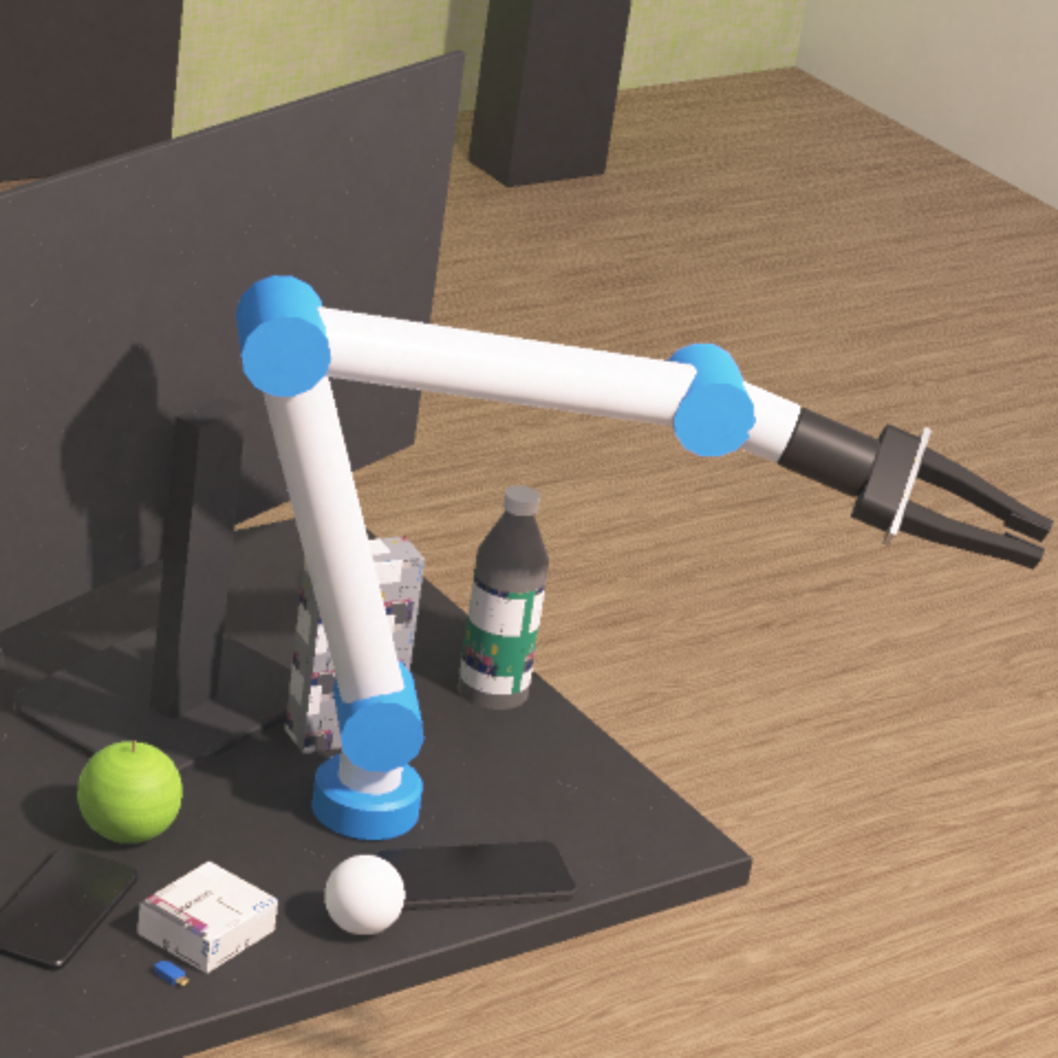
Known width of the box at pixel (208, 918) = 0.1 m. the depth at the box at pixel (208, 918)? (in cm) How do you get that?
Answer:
Actual span ~ 10.0 cm, as given
Opposite edges: (163, 891), (253, 943)
Span in the image = sqrt((253 - 163)**2 + (943 - 891)**2) = 104 px
Focal length ~ 3170 px
Depth = focal length * actual span / span in the image = 3170 * 10.0 / 104 = 304.8 cm
